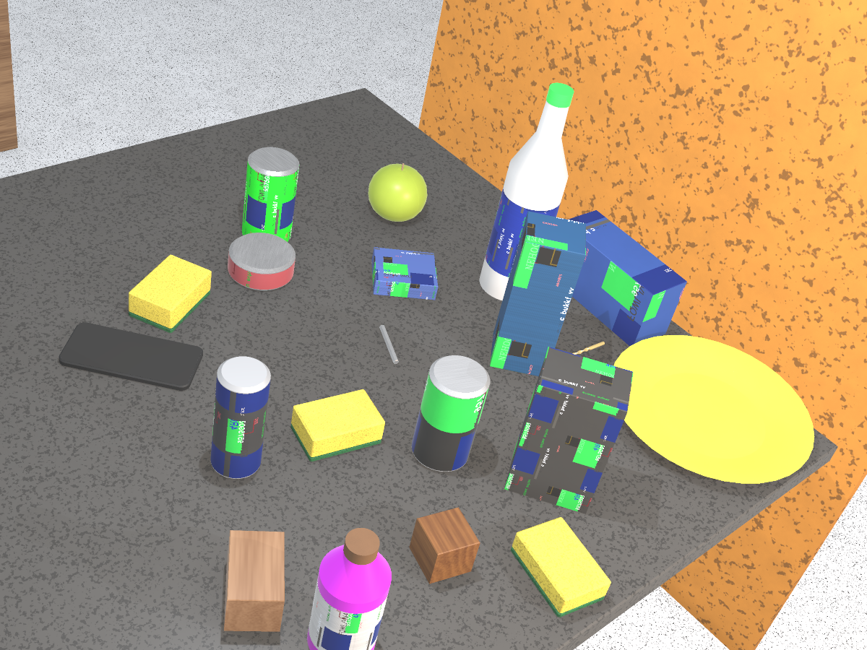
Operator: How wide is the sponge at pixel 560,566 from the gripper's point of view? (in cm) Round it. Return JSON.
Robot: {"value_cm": 6}
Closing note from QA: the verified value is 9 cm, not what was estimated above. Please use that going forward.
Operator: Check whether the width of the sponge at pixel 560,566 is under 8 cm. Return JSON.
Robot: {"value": false}
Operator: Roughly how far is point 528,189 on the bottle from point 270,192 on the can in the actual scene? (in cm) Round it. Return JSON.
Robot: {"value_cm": 46}
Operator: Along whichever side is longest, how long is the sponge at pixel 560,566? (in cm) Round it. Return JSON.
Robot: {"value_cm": 14}
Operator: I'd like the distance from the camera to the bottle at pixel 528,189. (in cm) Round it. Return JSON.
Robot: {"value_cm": 192}
